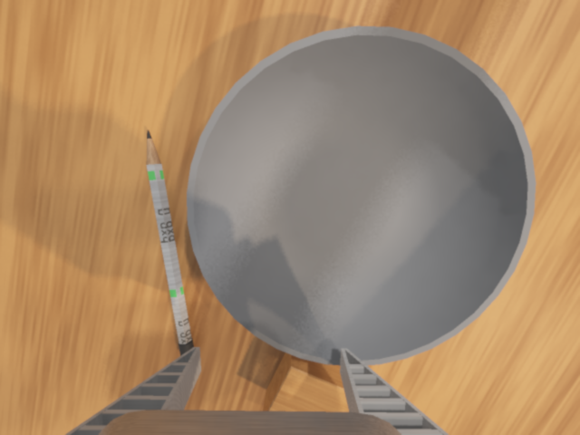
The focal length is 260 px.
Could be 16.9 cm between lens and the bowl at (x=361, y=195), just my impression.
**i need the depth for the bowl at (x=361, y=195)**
13.8 cm

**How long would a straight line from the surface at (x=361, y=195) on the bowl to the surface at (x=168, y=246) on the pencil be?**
10.9 cm

